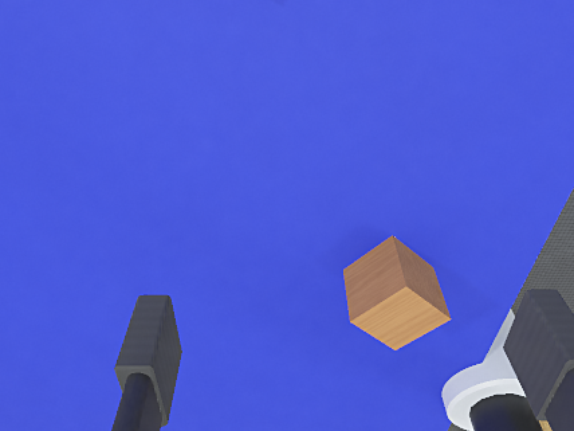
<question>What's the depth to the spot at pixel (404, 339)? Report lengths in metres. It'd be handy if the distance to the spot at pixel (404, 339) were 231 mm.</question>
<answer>Around 0.314 m</answer>
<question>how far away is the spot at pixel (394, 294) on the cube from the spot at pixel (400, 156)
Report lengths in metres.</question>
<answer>Around 0.083 m</answer>
